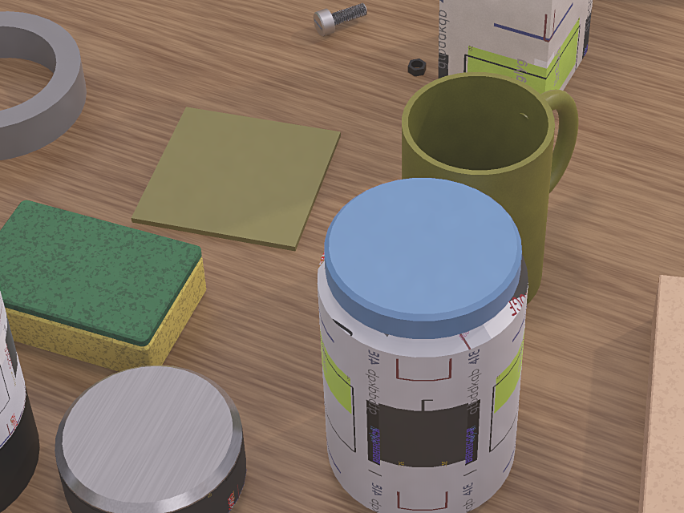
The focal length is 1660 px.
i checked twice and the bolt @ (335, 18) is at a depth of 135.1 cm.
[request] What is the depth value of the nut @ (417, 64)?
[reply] Depth: 132.6 cm.
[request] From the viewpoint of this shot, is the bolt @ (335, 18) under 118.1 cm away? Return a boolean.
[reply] false
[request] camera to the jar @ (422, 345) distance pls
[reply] The camera is 90.6 cm from the jar @ (422, 345).
